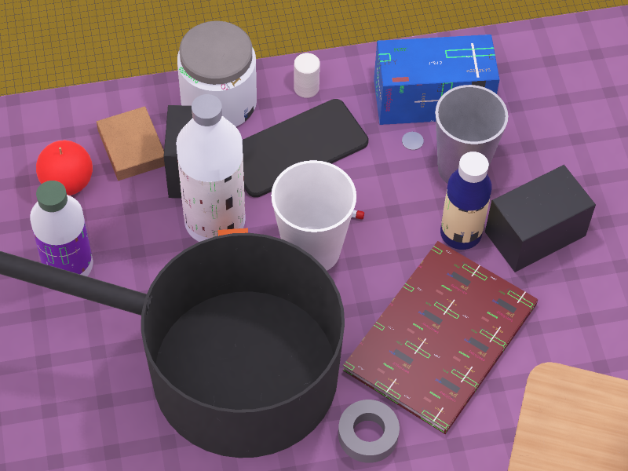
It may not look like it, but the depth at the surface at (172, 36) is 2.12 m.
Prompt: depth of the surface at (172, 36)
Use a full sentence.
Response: The distance from the camera to the surface at (172, 36) is 2.12 m.

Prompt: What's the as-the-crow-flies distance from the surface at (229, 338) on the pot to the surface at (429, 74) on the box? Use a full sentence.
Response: Measured point to point, the surface at (229, 338) on the pot and the surface at (429, 74) on the box are 0.27 m apart.

